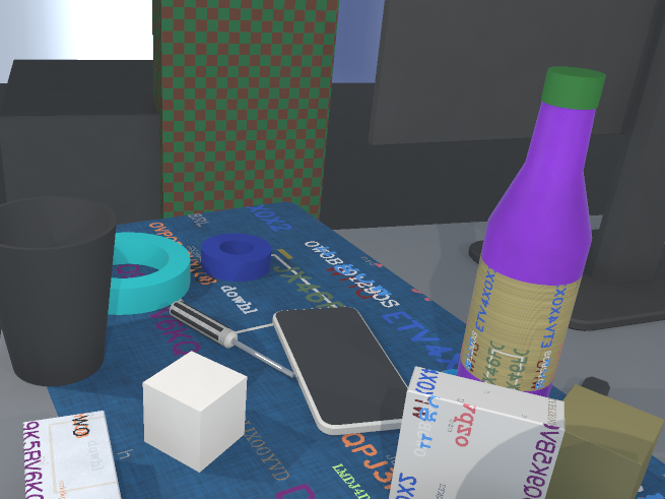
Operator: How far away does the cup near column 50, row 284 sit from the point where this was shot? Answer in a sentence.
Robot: It's 17.2 inches away.
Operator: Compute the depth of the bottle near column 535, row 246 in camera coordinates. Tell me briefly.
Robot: Depth: 16.7 inches.
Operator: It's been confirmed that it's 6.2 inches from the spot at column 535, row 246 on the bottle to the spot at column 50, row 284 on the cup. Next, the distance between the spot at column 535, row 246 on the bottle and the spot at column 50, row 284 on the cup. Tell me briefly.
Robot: 6.2 inches
